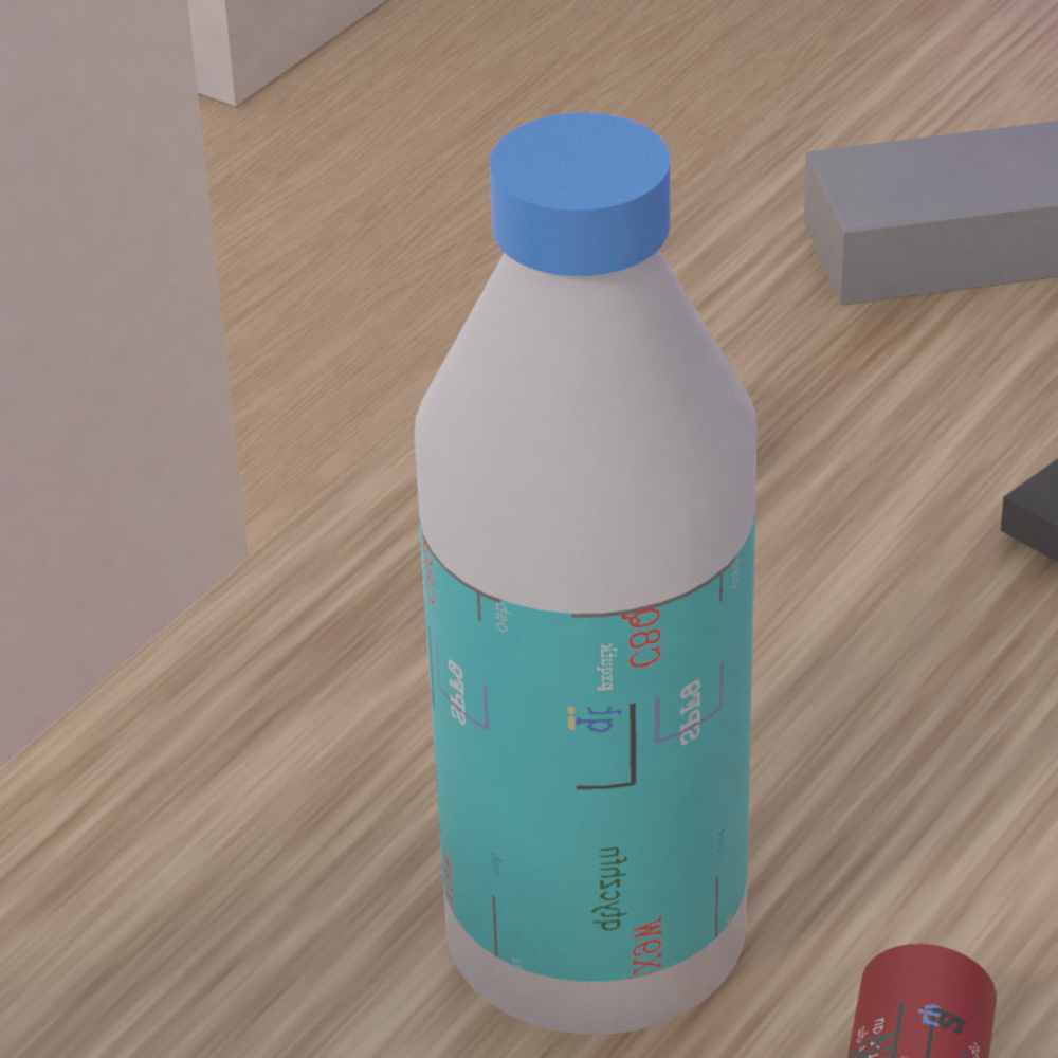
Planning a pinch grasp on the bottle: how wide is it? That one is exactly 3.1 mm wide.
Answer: It looks closer to 59 mm, so I'd double-check that 3.1 mm.
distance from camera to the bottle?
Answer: Approximately 542 mm
